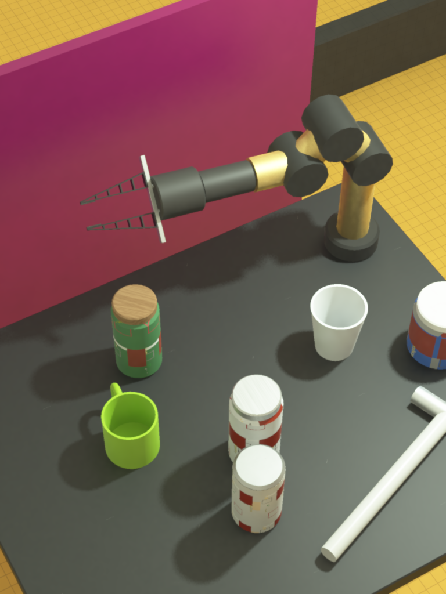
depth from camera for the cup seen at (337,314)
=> approx. 183 centimetres
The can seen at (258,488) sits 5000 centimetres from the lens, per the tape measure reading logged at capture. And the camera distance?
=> 5000 centimetres can't be right. It looks like about 156 centimetres.
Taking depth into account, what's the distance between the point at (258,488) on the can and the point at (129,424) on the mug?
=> approx. 27 centimetres
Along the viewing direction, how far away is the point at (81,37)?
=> approx. 178 centimetres
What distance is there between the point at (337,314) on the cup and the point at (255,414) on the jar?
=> approx. 29 centimetres
